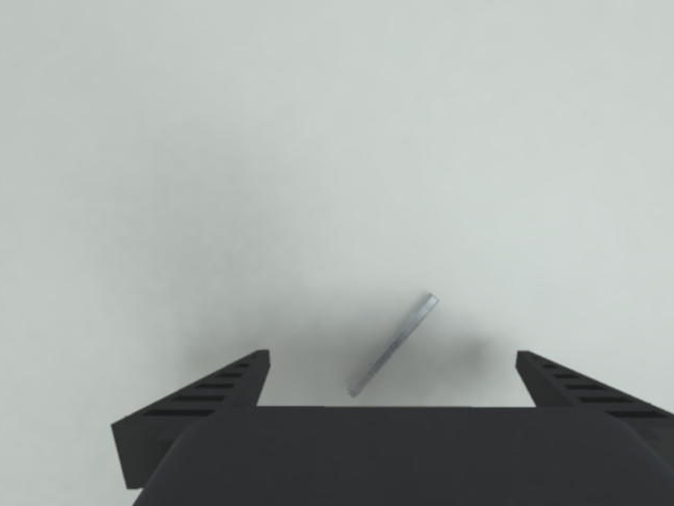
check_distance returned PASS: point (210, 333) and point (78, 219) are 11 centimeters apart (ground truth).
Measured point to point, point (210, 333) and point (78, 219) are 11 centimeters apart.
